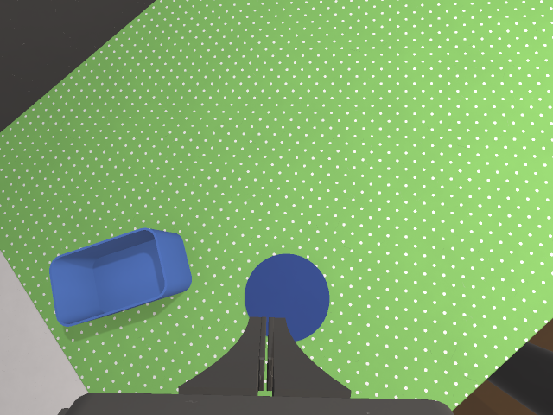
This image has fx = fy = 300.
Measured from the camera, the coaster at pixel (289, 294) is 36.5 cm away.
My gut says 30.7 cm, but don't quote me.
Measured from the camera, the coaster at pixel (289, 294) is 36.5 cm away.
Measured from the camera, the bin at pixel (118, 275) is 39.4 cm away.
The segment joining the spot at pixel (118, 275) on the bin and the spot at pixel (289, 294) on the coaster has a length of 22.6 cm.
